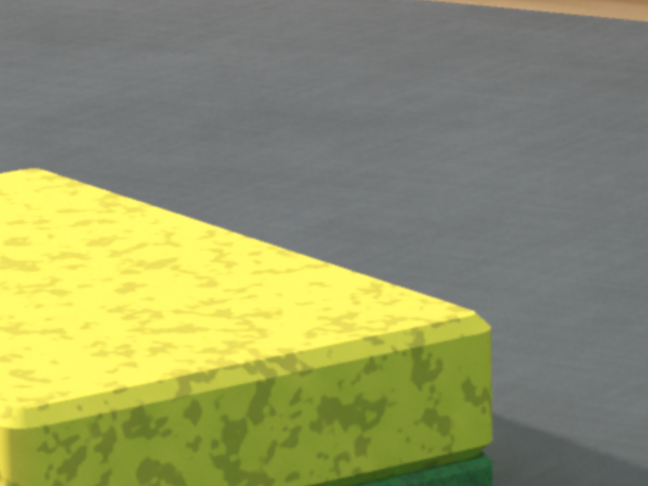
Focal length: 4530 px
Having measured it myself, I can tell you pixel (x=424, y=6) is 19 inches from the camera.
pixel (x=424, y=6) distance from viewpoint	19 inches
